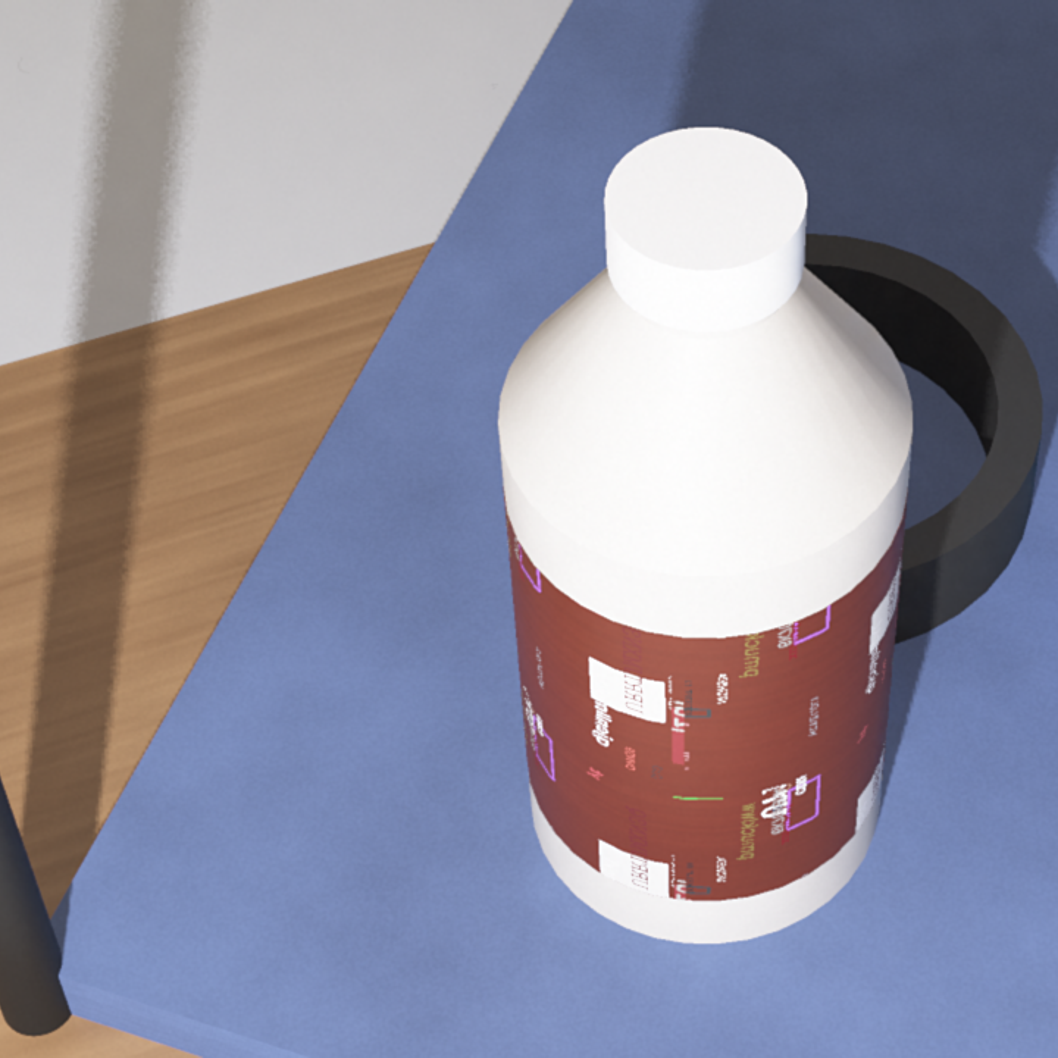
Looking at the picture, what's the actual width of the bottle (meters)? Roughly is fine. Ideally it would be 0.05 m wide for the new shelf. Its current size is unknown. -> 0.06 m
